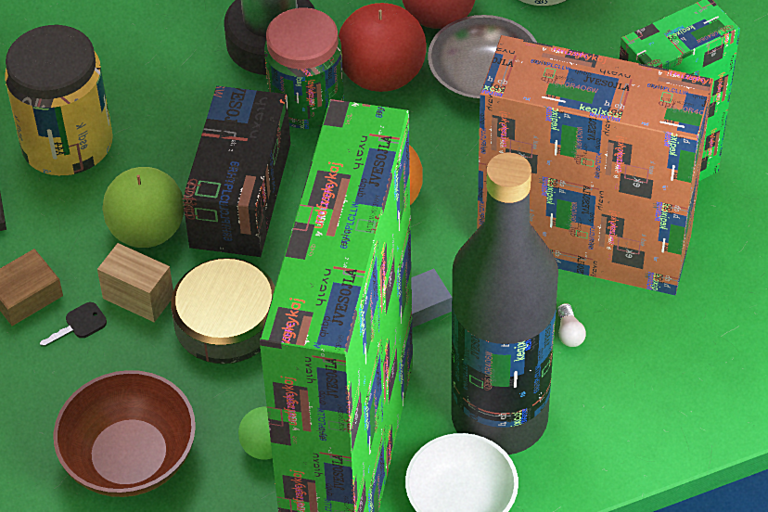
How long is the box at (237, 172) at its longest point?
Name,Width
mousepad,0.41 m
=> Along its longest axis, the box at (237, 172) measures 0.14 m.
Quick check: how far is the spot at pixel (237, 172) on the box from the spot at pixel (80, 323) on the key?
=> The direct distance between the spot at pixel (237, 172) on the box and the spot at pixel (80, 323) on the key works out to 0.18 m.
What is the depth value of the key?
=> The distance from the camera to the key is 1.72 m.
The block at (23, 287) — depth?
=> The range from the camera to the block at (23, 287) is 1.72 m.
